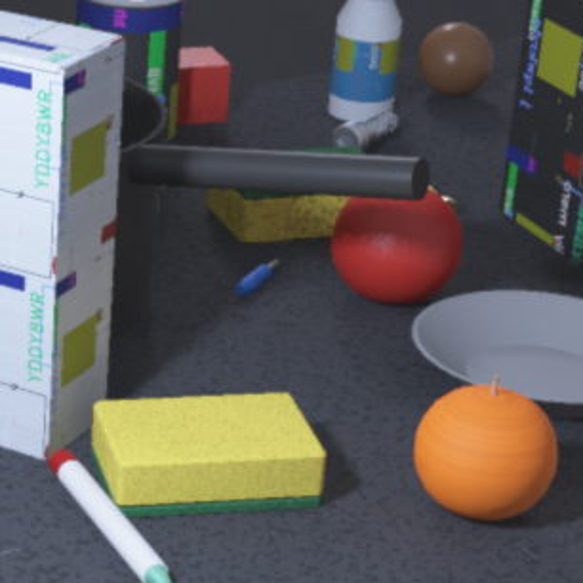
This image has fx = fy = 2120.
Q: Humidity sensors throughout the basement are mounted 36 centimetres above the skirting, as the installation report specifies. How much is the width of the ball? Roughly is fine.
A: 5 centimetres
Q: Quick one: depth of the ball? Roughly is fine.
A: 158 centimetres
